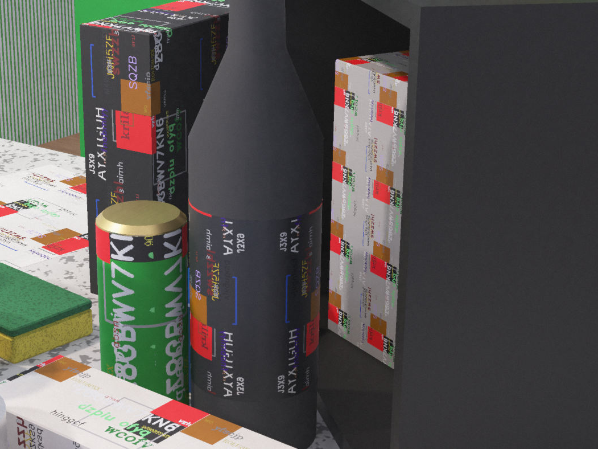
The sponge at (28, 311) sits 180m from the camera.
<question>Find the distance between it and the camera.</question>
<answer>180m can't be right. It looks like about 0.879m.</answer>
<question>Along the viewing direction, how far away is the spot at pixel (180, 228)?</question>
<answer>Roughly 0.74m.</answer>
